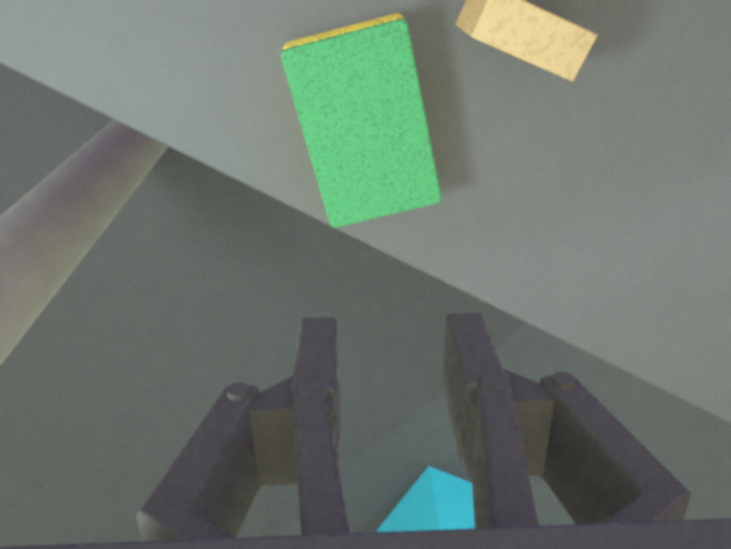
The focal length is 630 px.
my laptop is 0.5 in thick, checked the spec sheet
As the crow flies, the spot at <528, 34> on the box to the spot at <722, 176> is 8 in.
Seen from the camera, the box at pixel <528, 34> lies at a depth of 13 in.
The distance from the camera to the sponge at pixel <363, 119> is 15 in.
